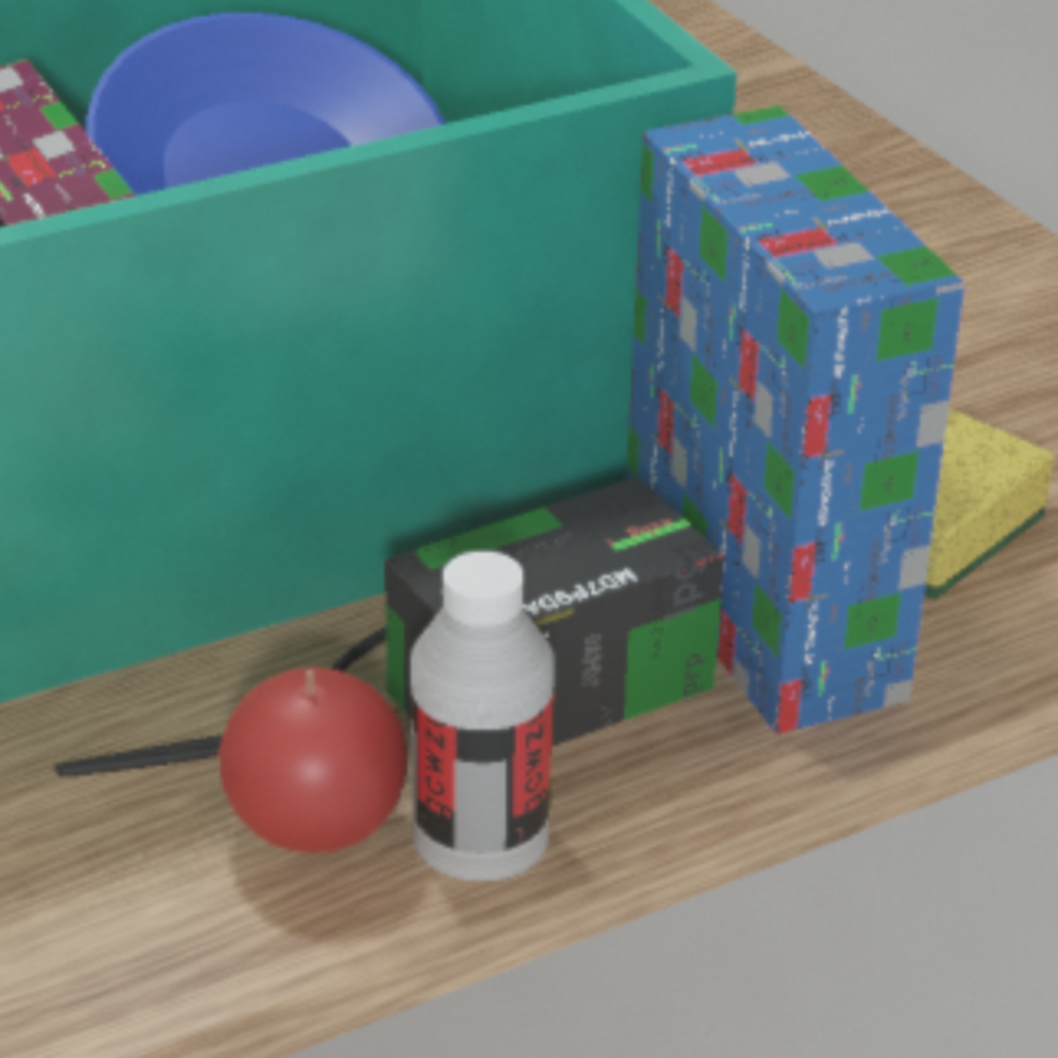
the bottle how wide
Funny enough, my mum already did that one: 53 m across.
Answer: Roughly 53 millimeters. The 53 m figure must have the wrong number or unit.
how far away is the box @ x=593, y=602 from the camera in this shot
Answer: about 1158 millimeters
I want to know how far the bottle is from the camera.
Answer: about 1083 millimeters
